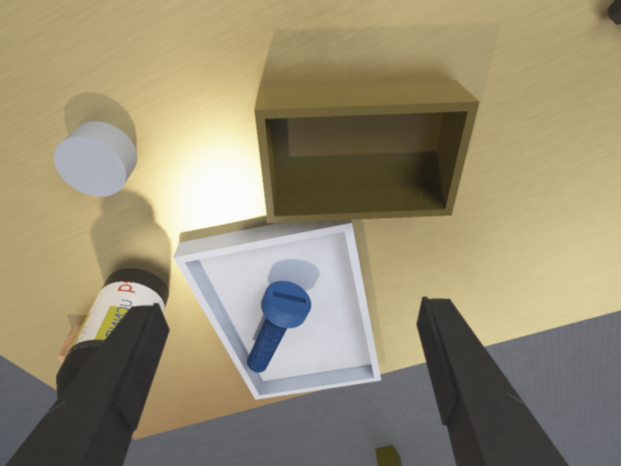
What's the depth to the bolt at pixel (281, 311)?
287 mm
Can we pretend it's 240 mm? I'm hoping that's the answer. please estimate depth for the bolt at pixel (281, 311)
287 mm
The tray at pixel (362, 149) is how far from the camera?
248 mm
